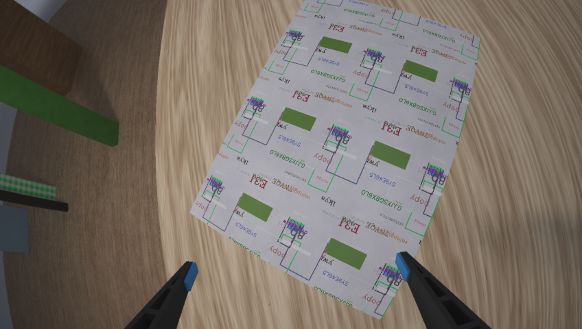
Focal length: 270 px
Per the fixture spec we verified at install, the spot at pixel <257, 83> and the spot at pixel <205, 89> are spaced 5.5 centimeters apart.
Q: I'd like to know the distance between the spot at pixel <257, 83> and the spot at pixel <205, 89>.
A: 5.5 centimeters
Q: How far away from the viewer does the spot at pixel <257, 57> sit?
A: Approximately 23.3 centimeters
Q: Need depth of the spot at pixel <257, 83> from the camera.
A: Approximately 22.5 centimeters
